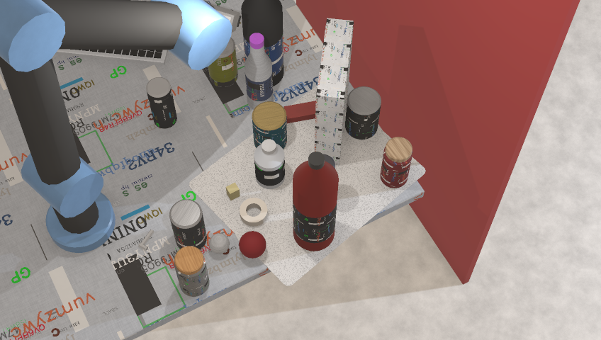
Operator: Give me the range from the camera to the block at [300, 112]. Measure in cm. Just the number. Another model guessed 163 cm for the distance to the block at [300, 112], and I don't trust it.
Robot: 216
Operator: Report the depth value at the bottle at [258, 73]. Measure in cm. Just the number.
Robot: 207
